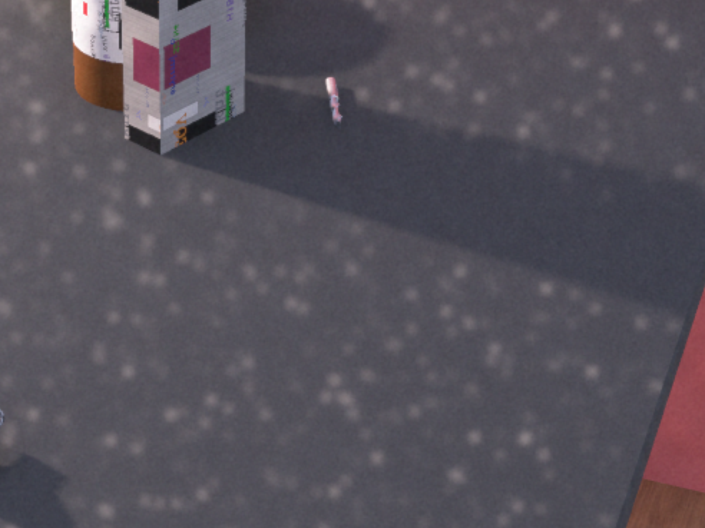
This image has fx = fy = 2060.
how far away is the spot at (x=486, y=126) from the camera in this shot 5 ft
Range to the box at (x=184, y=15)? 4.7 ft
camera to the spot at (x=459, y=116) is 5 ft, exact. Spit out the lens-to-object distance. 5 ft
